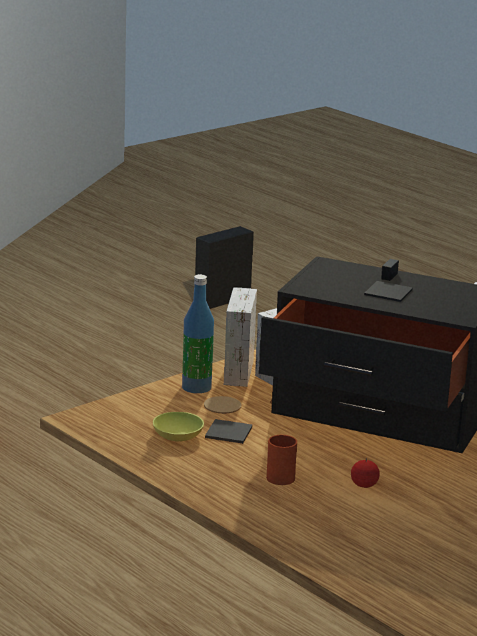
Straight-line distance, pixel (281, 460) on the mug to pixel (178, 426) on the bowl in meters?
Somewhere around 0.36 meters.
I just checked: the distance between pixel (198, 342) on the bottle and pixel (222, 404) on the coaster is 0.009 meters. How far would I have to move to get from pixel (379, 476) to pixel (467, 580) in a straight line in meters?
Just about 0.42 meters.
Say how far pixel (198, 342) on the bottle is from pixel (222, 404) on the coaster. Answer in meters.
Roughly 0.17 meters. The 0.009 meters figure must have the wrong number or unit.
